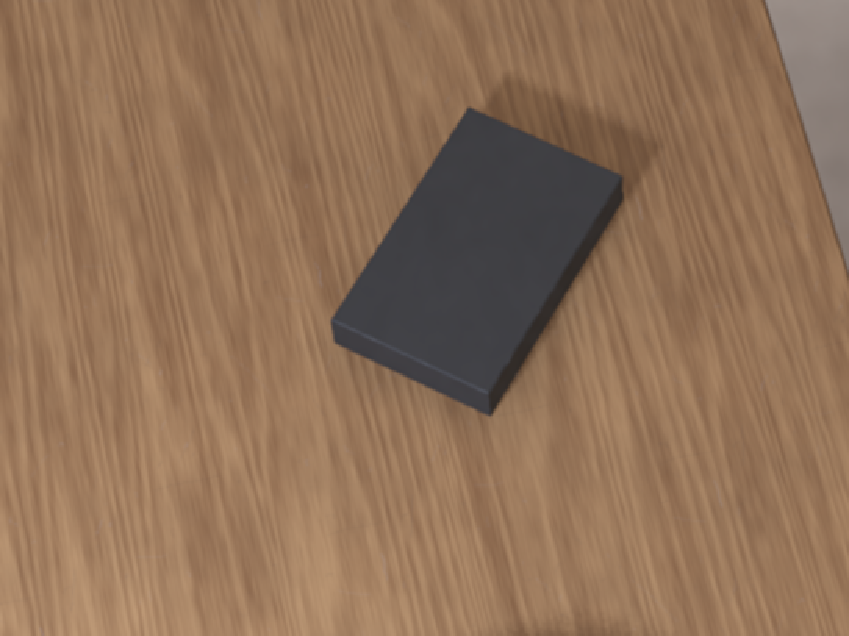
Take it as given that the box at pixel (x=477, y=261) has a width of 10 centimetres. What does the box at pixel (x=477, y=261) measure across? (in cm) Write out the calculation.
Real size ≈ 10.0 cm (from the question)
Answer: 10.0 cm
